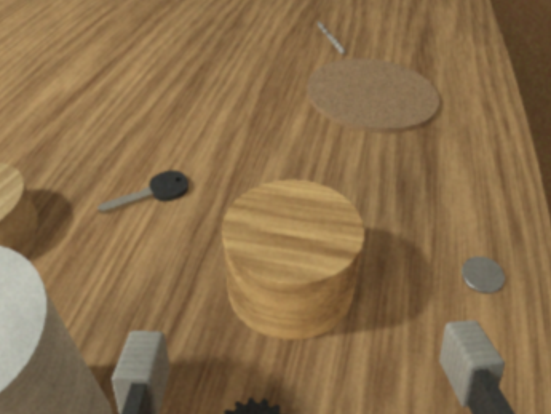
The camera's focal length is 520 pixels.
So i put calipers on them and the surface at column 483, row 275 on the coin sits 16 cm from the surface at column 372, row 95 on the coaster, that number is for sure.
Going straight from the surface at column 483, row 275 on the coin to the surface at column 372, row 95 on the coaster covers 16 cm.
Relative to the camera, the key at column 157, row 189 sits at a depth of 28 cm.
